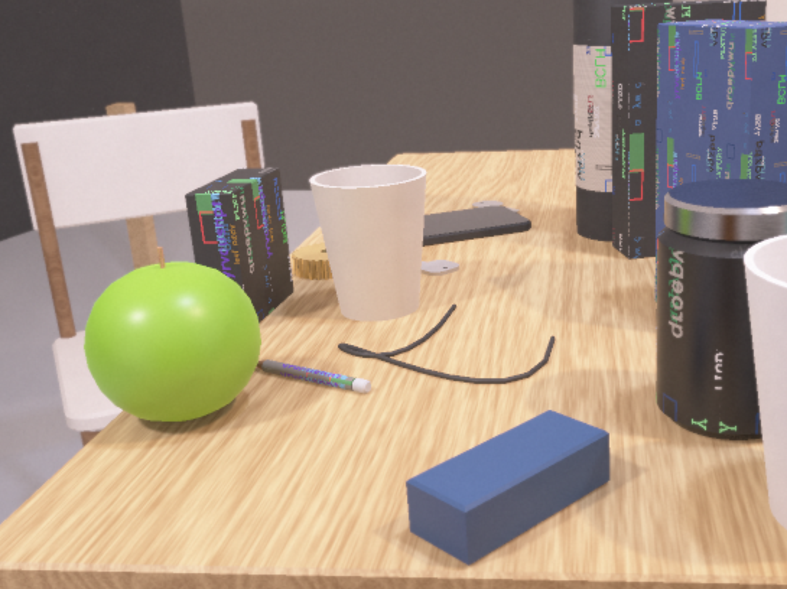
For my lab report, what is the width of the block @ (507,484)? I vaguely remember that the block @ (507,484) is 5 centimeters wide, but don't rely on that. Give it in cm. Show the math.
Depth ≈ 36.9 cm
Endpoints: (488, 441), (531, 526)
Size in pixels = √((531 − 488)² + (526 − 441)²) = 95 px
Focal length ≈ 950 px
Physical size = depth × size in pixels / focal length = 36.9 × 95 / 950 = 3.7 cm
